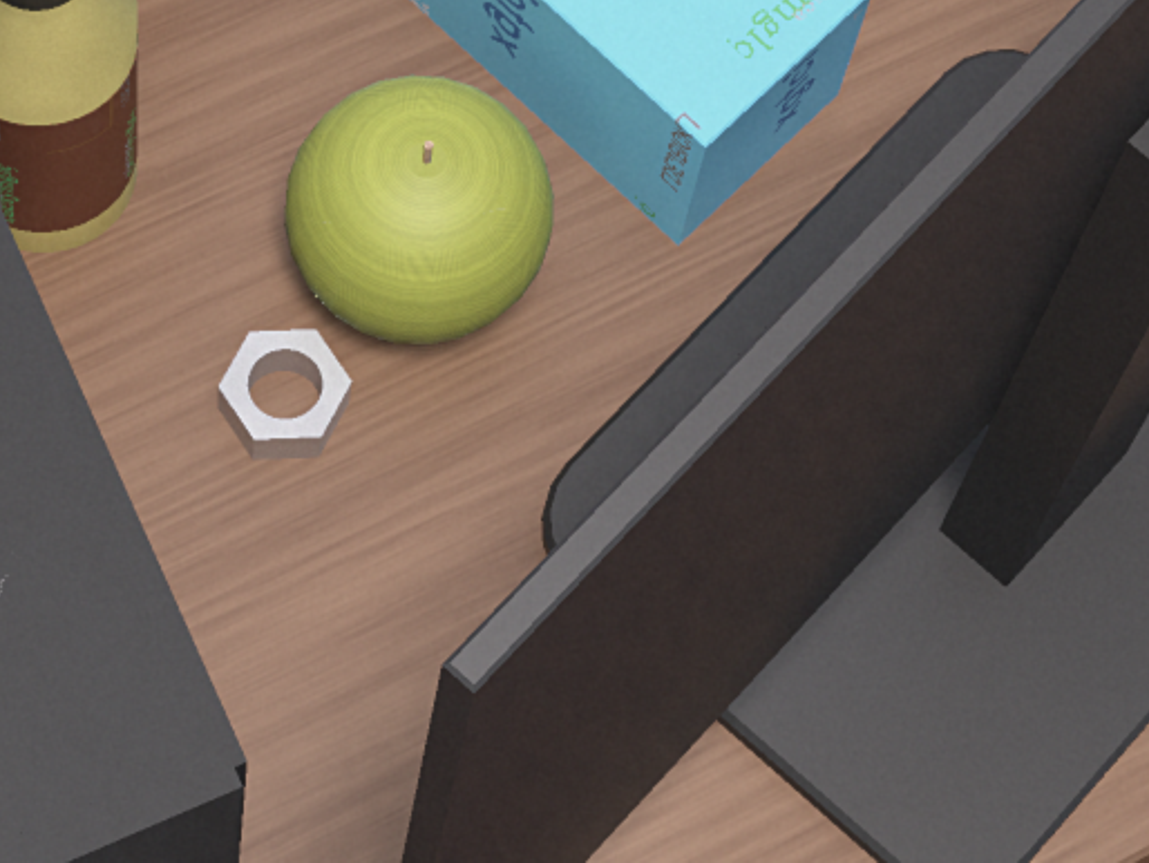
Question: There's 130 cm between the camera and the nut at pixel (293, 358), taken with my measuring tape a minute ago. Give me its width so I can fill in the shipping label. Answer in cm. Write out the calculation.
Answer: Distance ≈ 130.0 cm, as given
Opposite edges: (219, 397), (349, 392)
Apparent span = √((349 − 219)² + (397 − 392)²) = 130 px
Focal length ≈ 4490 px
True span = distance × apparent span / focal length = 130.0 × 130 / 4490 = 3.8 cm
